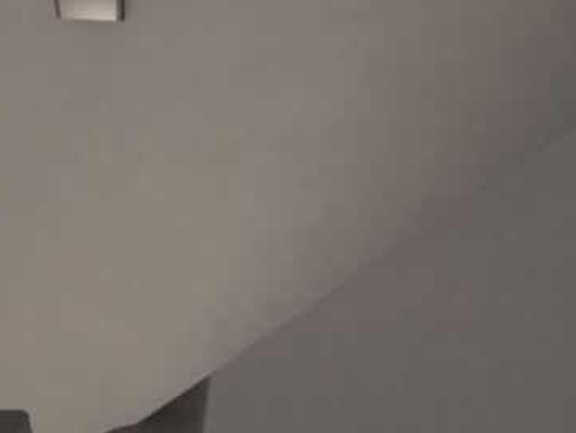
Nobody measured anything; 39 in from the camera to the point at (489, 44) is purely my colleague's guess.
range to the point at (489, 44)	15 in
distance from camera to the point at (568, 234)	57 in
